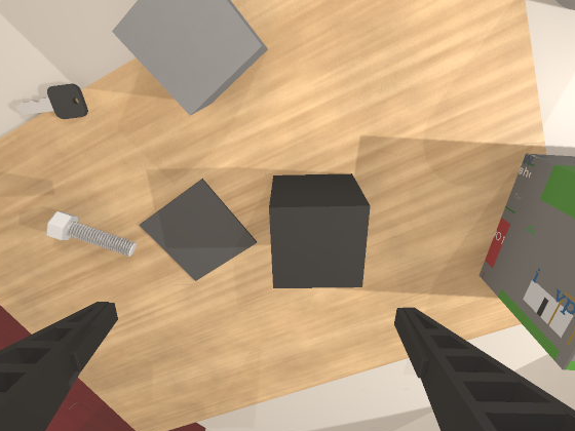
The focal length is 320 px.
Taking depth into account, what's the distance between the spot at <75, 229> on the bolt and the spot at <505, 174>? 31.3cm
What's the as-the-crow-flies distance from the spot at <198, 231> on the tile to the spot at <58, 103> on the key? 12.4cm
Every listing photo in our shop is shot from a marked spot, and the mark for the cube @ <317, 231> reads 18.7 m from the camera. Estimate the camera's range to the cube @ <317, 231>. That 18.7 m doesn't fit this picture. I'd estimate 18.7cm.
